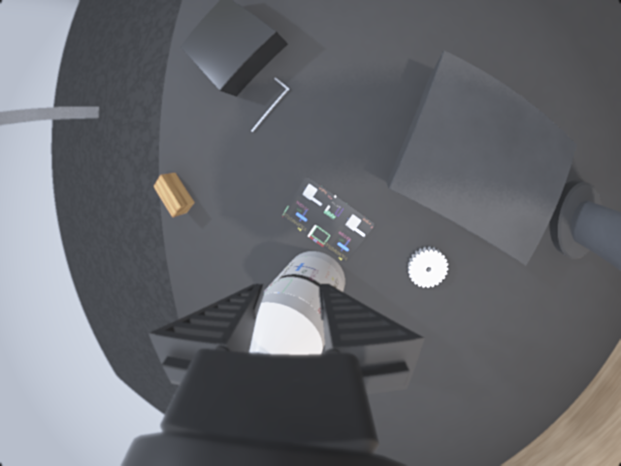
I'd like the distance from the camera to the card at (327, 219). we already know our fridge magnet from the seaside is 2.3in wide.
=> 9.8in.
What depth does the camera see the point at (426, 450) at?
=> 12.9in.
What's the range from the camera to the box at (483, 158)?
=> 5.3in.
